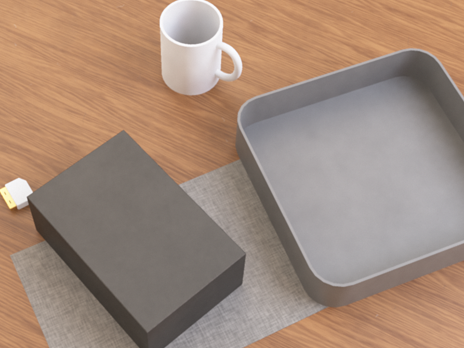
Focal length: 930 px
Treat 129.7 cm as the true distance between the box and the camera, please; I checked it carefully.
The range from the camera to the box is 129.7 cm.
